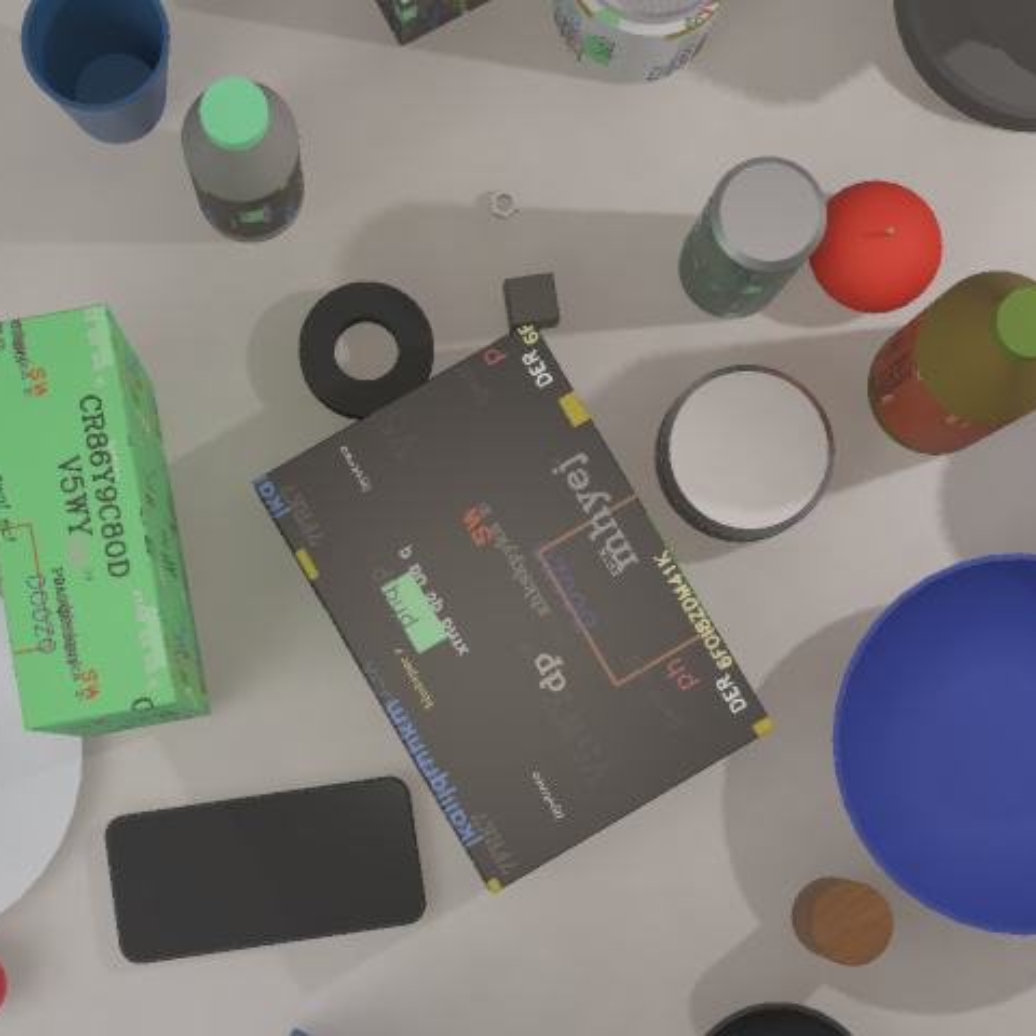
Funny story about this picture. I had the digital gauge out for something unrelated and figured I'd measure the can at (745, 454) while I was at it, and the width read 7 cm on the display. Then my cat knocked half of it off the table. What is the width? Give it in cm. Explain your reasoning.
Real span = 7.0 cm (from the question)
So the width is 7.0 cm.
